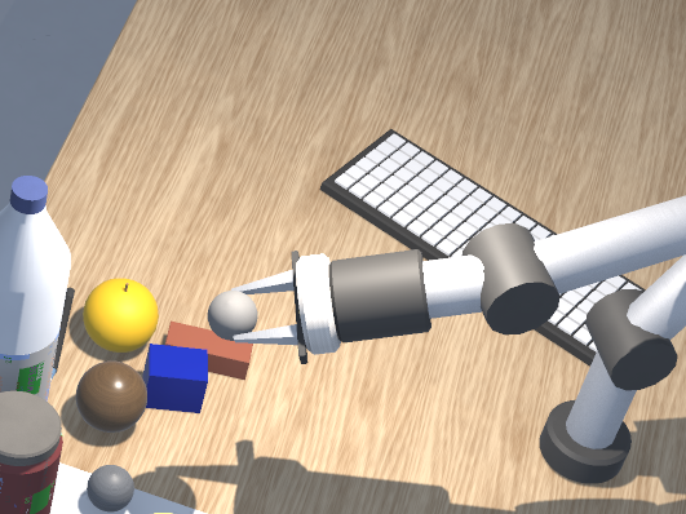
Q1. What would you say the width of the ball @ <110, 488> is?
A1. roughly 4 centimetres

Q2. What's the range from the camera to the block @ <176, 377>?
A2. roughly 207 centimetres

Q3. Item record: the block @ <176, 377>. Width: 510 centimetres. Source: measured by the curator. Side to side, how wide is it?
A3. Roughly 6 centimetres. The 510 centimetres figure must have the wrong number or unit.

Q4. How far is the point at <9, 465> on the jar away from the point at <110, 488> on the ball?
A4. roughly 13 centimetres

